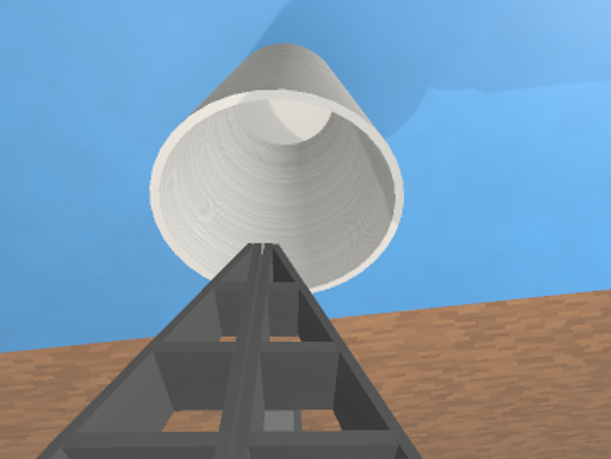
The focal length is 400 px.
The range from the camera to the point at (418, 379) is 1552 millimetres.
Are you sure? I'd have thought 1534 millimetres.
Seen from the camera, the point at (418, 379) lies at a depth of 1552 millimetres.
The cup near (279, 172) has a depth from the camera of 219 millimetres.
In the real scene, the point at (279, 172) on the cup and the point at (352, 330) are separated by 1206 millimetres, point to point.
